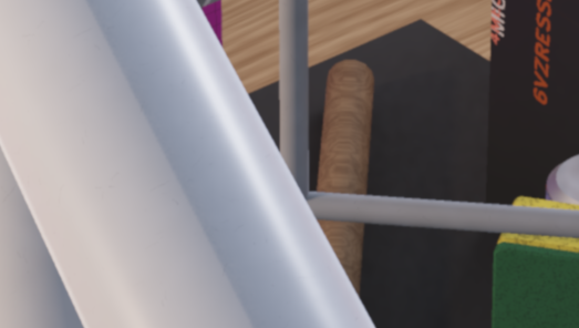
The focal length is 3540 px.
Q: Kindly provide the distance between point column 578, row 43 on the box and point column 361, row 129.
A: around 18.5 centimetres
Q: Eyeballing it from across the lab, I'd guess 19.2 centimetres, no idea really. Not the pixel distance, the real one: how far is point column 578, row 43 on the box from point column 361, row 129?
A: around 18.5 centimetres
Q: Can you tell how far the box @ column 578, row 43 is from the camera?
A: around 166.3 centimetres
